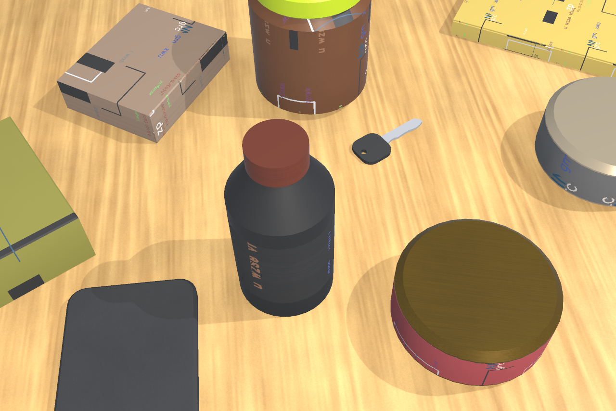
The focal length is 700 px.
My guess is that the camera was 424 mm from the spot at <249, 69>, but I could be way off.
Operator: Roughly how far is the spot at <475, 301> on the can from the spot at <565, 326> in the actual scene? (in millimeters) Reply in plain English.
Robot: approx 66 mm
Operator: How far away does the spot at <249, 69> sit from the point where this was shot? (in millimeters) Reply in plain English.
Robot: The spot at <249, 69> sits about 505 mm away.
